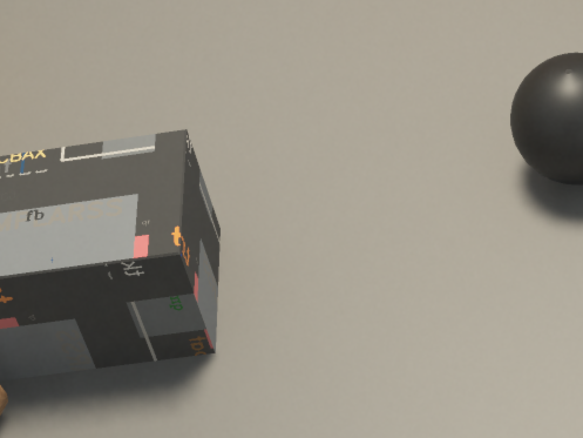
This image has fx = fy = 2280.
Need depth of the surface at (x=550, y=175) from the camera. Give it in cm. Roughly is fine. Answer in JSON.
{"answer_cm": 97}

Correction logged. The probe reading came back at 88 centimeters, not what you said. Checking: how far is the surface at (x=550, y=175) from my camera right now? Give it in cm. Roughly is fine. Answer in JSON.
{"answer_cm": 88}

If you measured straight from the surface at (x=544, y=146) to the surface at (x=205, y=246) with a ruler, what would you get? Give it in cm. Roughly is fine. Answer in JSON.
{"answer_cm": 14}

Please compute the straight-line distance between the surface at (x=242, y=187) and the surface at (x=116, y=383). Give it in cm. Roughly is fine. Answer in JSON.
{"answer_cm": 11}

